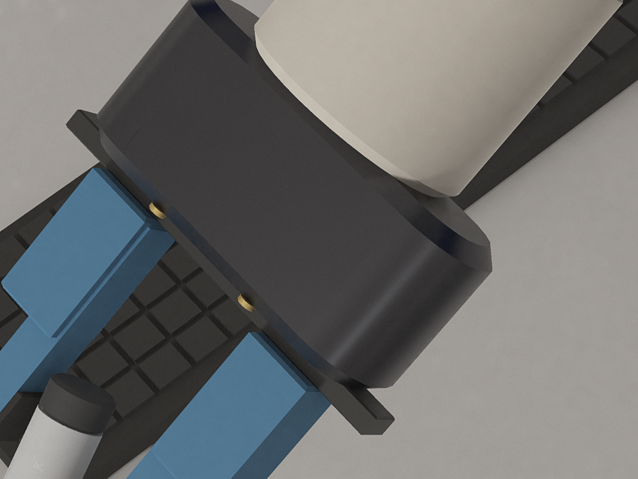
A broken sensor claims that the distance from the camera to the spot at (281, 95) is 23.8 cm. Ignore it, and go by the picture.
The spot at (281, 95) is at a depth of 49.7 cm.
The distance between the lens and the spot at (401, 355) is 49.6 cm.
